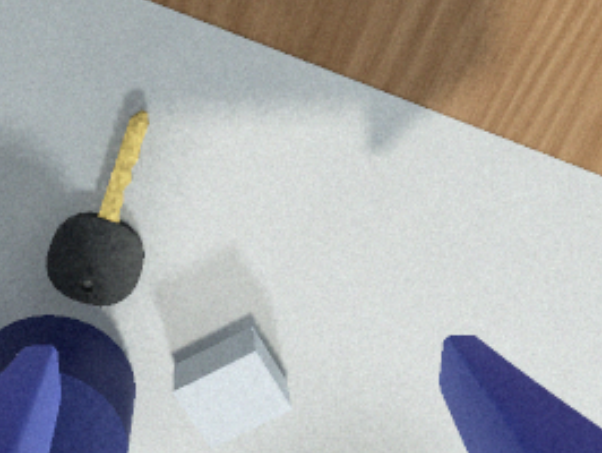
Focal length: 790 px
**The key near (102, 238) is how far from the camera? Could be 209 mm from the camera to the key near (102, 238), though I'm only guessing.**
About 223 mm

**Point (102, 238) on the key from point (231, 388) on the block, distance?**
About 58 mm

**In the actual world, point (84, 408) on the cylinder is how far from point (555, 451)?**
About 134 mm

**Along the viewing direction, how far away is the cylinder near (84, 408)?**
About 212 mm

